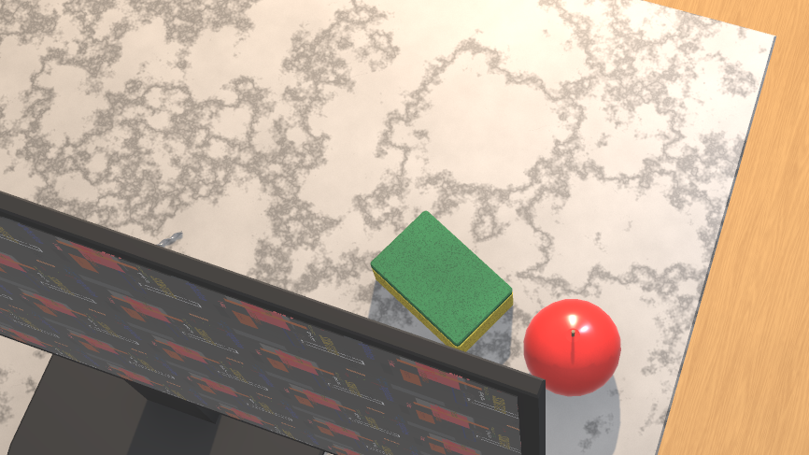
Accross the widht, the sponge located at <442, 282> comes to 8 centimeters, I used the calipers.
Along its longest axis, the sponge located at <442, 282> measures 12.1 centimeters.
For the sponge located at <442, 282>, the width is 8 centimeters.
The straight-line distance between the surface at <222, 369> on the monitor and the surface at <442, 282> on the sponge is 40.6 centimeters.
